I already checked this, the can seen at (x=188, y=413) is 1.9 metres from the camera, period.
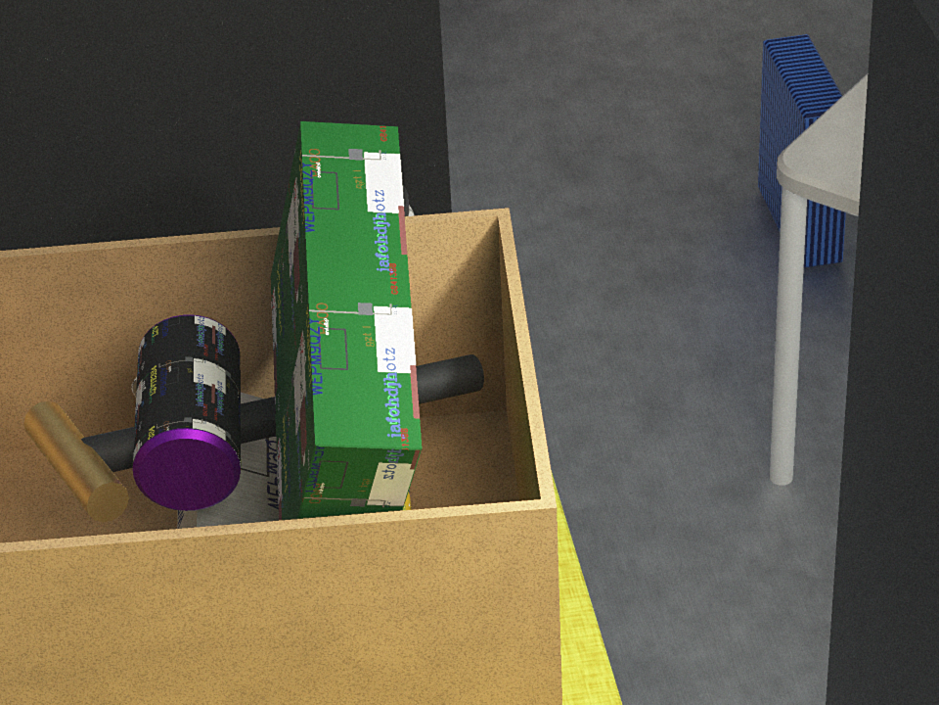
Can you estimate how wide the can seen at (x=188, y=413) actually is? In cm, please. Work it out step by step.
Distance from the camera ≈ 190.0 cm (as stated)
Edges: (135, 412), (240, 412)
Size in the image = 240 - 135 = 105 px
Focal length ≈ 2400 px
Actual size = distance from the camera * size in the image / focal length = 190.0 * 105 / 2400 = 8.3 cm
